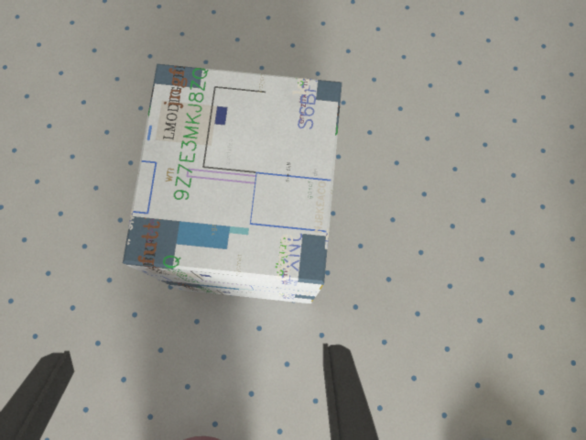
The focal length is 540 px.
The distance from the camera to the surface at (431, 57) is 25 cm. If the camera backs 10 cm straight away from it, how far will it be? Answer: 35 cm.
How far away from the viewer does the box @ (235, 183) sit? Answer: 15 cm.
